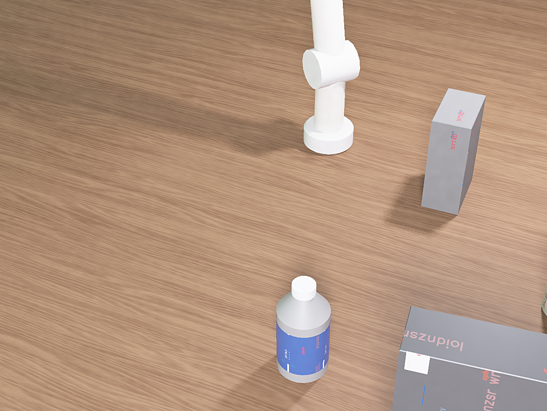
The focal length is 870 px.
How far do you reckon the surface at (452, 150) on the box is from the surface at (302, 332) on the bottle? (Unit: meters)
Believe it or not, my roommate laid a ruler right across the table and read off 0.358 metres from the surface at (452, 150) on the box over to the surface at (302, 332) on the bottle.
0.358 metres.
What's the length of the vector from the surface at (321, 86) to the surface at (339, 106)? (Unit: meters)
About 0.054 metres.
